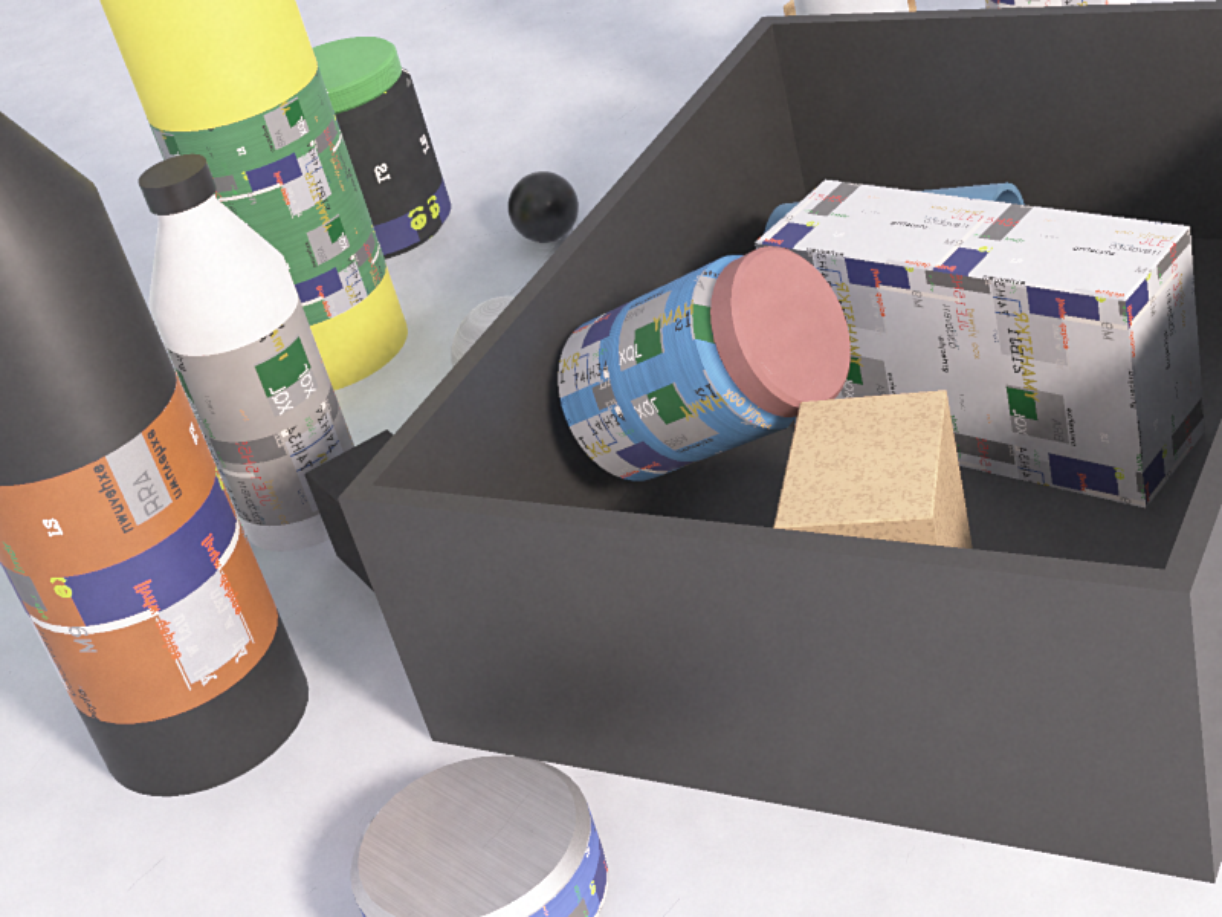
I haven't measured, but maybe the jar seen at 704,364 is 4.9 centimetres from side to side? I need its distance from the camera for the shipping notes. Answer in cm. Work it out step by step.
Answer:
Physical size ≈ 6.8 cm
Edges: (667, 285), (741, 444)
Size in pixels = √((741 − 667)² + (444 − 285)²) = 175 px
Focal length ≈ 1920 px
Distance from the camera = focal length × physical size ÷ size in pixels = 1920 × 6.8 ÷ 175 = 74.6 cm
